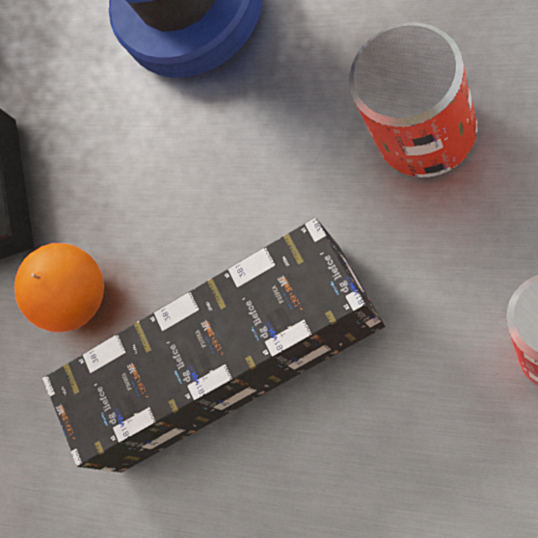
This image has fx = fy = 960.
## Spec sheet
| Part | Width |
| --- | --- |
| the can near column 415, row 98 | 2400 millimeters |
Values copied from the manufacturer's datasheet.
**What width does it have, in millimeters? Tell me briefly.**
Roughly 72 millimeters. The 2400 millimeters figure must have the wrong number or unit.

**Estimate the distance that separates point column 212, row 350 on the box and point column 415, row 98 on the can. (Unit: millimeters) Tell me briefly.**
216 millimeters or so.

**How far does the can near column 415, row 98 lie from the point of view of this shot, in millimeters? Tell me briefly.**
621 millimeters.

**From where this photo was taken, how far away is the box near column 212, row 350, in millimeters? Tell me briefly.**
Roughly 664 millimeters from the viewpoint.

